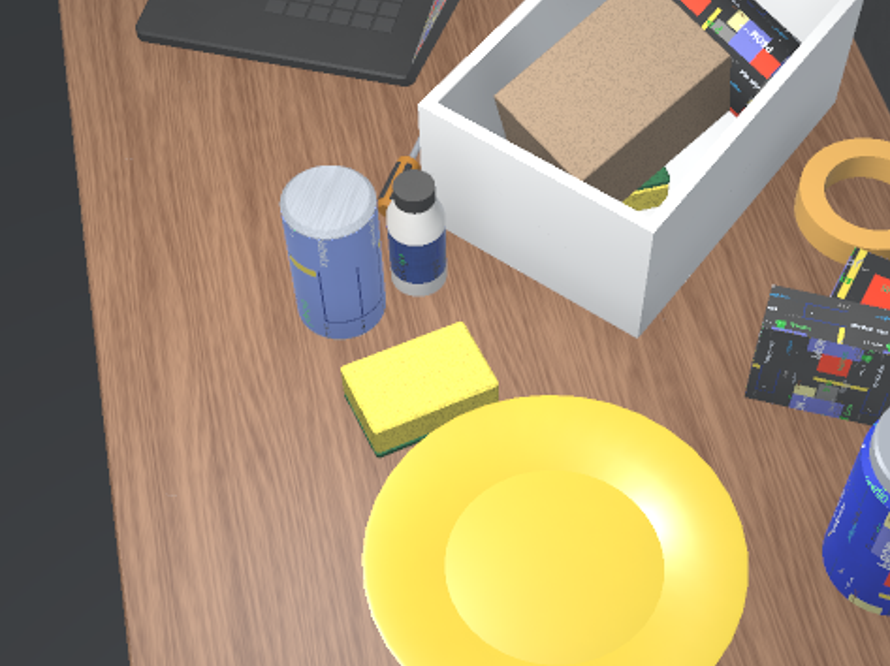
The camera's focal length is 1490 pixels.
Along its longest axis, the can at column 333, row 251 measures 13 cm.
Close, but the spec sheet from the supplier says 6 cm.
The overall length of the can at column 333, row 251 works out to 6 cm.
